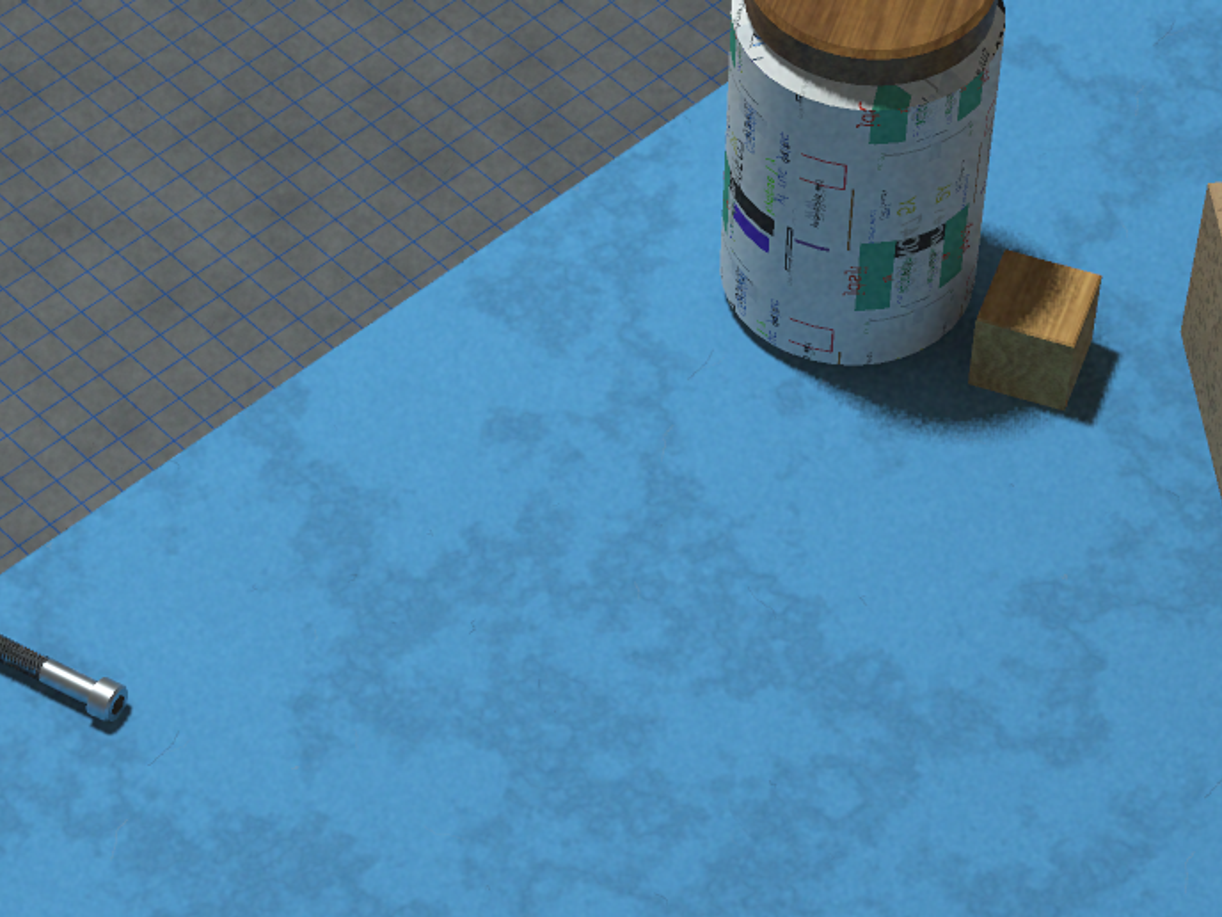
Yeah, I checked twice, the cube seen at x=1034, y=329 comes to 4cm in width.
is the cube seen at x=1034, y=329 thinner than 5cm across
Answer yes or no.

yes

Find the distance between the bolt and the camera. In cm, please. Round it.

136cm

